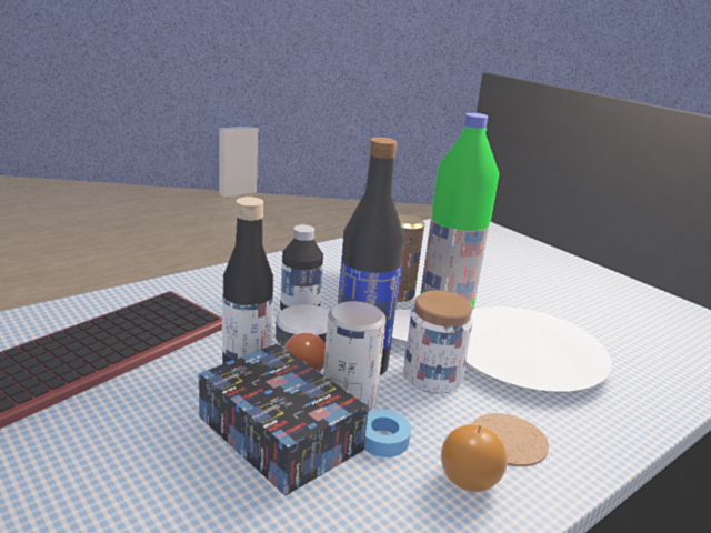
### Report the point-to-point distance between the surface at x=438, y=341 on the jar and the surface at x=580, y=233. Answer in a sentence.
They're about 63.3 cm apart.

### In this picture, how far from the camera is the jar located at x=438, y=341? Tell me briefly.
77 cm or so.

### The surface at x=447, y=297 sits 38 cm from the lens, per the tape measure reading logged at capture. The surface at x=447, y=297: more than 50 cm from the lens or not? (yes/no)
No

